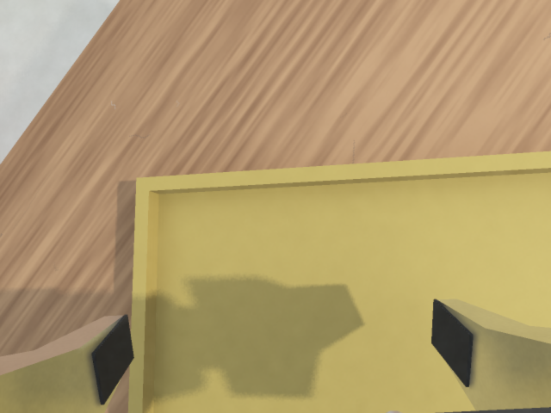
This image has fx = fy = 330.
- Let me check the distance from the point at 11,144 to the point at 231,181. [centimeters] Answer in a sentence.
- That's roughly 123.7 centimeters.
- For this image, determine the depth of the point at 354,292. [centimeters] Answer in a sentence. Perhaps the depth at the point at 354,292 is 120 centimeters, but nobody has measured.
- I'd estimate 13.2 centimeters.
